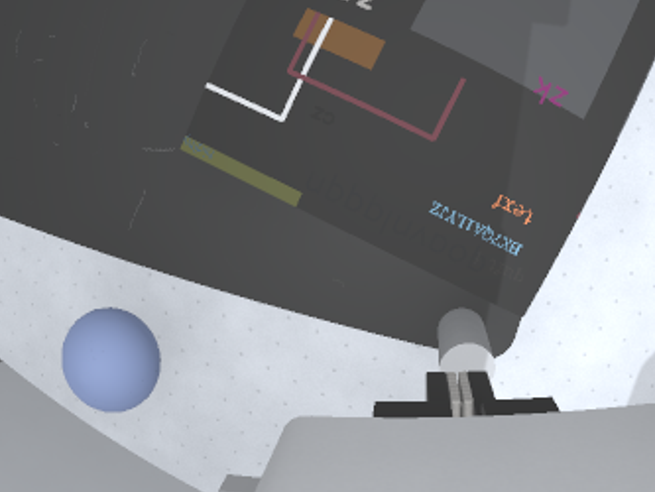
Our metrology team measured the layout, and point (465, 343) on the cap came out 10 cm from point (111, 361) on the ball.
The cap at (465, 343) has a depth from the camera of 11 cm.
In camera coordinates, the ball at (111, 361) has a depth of 13 cm.
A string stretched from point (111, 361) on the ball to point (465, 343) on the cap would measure 10 cm.
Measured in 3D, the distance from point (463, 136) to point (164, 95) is 9 cm.
